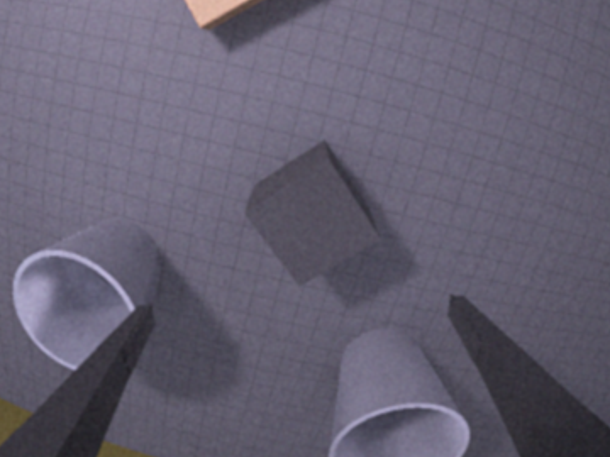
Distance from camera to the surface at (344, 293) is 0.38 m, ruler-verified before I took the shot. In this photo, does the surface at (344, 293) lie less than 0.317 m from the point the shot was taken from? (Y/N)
N

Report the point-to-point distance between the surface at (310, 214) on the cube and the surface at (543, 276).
approx. 0.244 m

